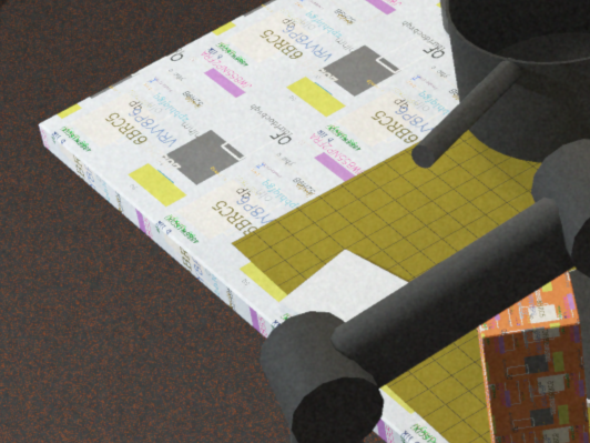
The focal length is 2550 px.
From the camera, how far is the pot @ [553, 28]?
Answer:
roughly 8 ft
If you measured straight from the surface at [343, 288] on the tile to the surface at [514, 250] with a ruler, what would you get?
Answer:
roughly 2.2 ft
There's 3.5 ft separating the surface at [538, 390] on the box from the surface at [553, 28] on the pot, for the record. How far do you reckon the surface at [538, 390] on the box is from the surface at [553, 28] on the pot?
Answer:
3.5 ft
